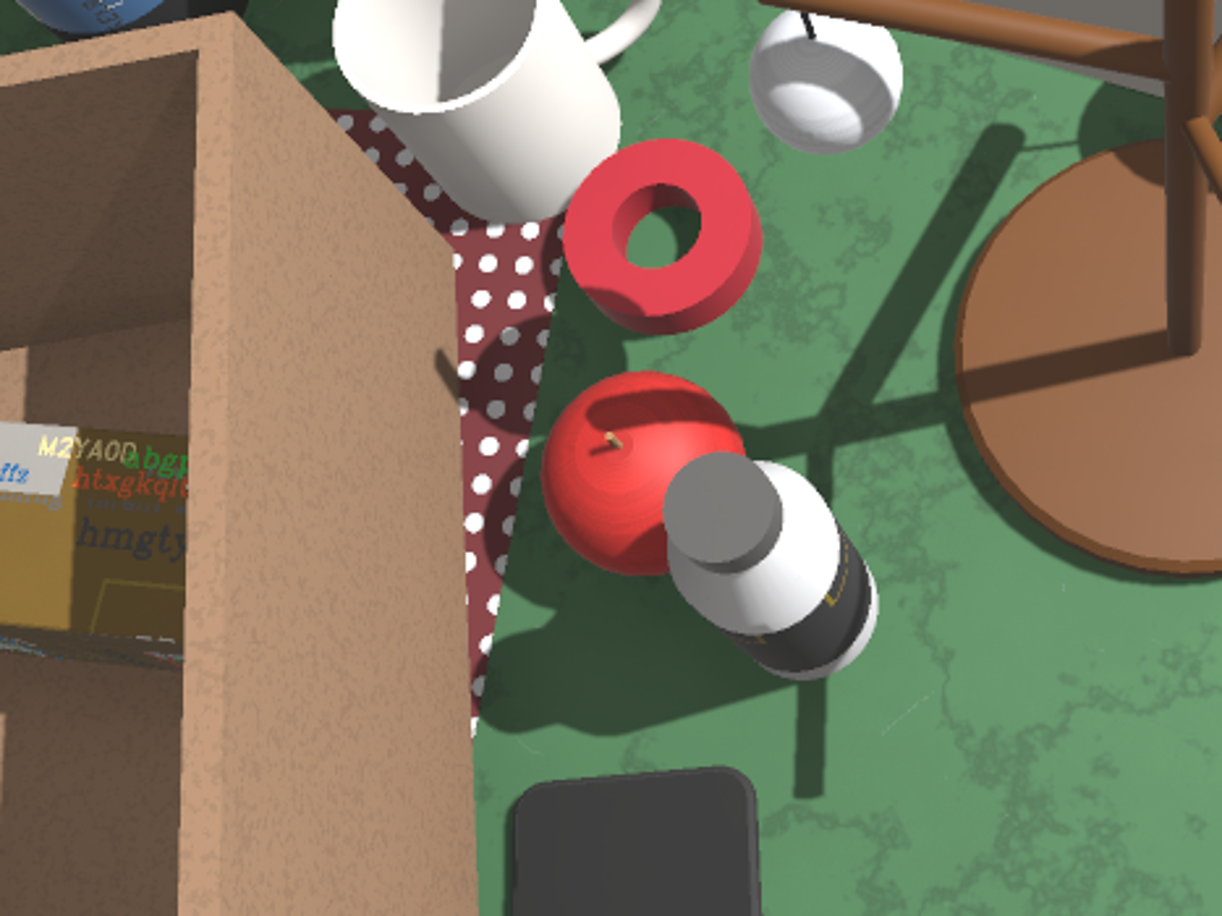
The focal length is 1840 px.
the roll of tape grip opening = 2.6 inches.
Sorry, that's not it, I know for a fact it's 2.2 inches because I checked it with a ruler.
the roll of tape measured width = 2.2 inches.
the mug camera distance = 22.3 inches.
